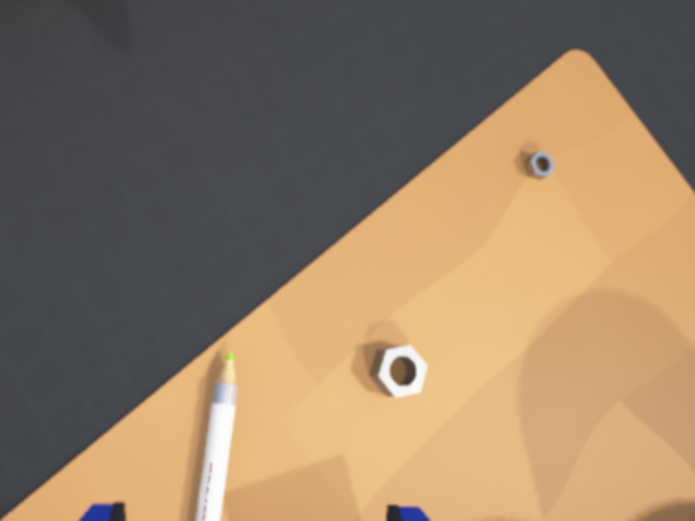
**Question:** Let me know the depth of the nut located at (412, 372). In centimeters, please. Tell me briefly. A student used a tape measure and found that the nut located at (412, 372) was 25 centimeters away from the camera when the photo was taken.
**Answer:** I'll go with the given 25 centimeters.

